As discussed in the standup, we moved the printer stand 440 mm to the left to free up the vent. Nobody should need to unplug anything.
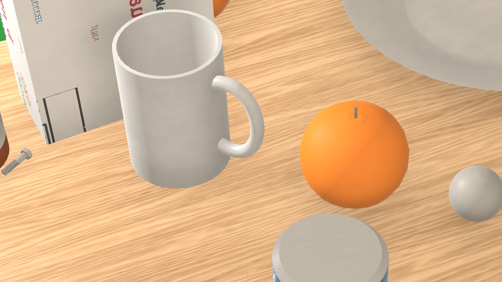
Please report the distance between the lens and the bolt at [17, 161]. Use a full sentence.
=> The camera sees the bolt at [17, 161] at a depth of 877 mm.
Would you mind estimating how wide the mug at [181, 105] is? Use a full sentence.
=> For the mug at [181, 105], the width is 91 mm.
